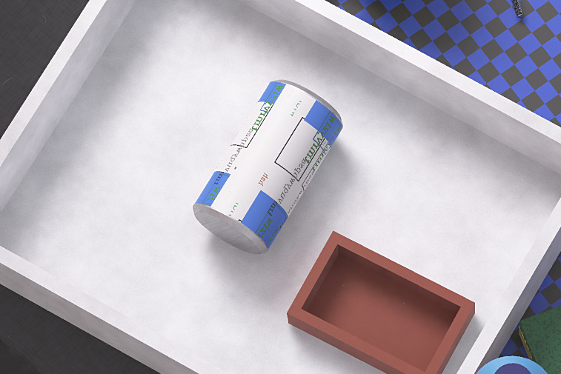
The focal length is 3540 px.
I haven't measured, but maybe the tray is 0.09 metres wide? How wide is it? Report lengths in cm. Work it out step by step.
Depth ≈ 267.5 cm
Endpoints: (357, 358), (404, 267)
Span in pixels = √((404 - 357)² + (358 - 267)²) = 102 px
Physical span = depth × span in pixels / focal length = 267.5 × 102 / 3540 = 7.7 cm
